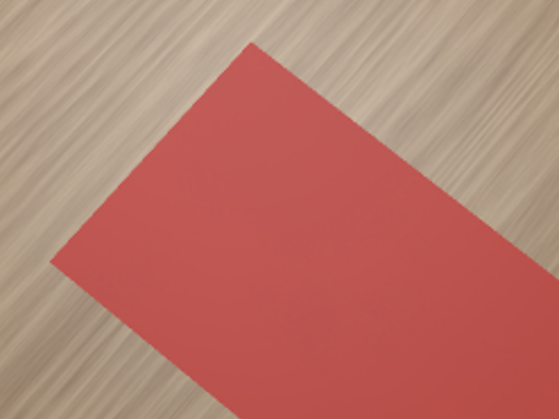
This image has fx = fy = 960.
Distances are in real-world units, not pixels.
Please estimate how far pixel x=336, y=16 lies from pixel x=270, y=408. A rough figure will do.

It's about 9cm.

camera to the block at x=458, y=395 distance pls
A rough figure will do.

Somewhere near 16cm.

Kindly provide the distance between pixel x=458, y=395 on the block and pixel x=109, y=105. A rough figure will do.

Roughly 10cm.

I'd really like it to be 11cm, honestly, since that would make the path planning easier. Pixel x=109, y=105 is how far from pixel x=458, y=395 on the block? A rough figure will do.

Estimated: 10cm.

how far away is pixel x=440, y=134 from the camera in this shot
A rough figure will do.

About 21cm.

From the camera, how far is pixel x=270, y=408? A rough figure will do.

The camera is 17cm from pixel x=270, y=408.

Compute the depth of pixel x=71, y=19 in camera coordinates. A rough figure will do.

The camera is 22cm from pixel x=71, y=19.

